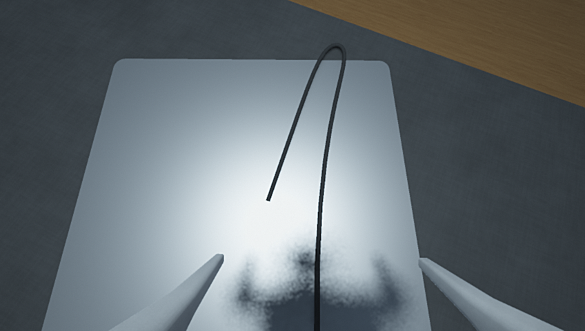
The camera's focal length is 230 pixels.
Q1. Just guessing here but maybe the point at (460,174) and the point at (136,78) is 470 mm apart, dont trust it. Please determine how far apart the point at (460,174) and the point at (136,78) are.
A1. roughly 363 mm

